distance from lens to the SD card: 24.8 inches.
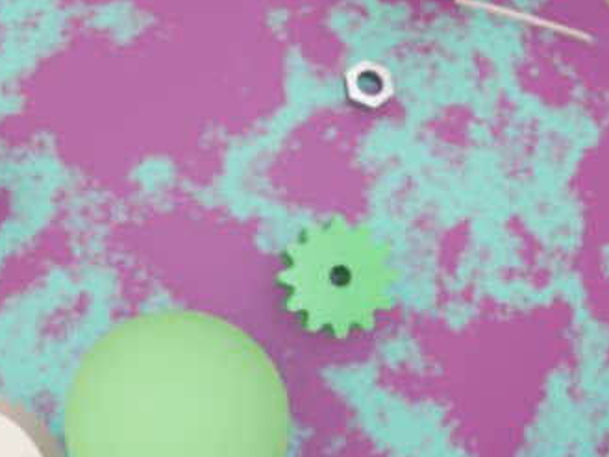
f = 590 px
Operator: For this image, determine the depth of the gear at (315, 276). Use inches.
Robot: 7.3 inches, roughly.
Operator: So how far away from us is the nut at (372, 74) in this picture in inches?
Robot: The depth is 8.5 inches.
